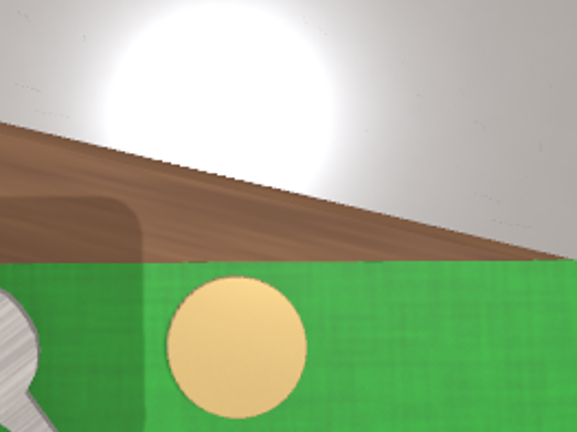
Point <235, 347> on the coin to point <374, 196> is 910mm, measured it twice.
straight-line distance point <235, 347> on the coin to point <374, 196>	910mm.
